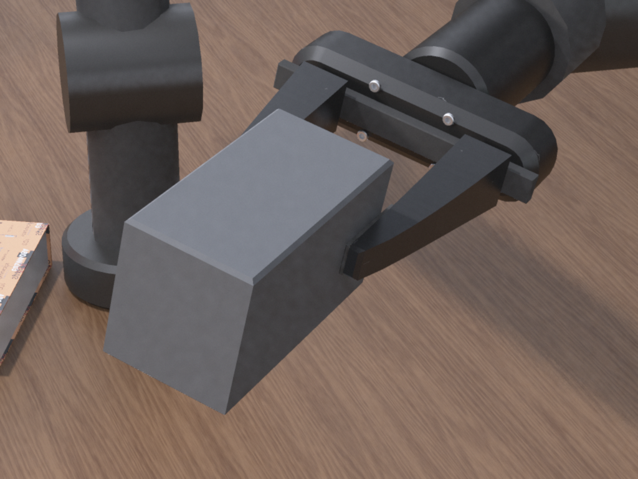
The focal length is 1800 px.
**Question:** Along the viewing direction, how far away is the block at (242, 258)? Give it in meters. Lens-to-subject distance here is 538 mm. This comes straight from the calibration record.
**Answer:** 0.538

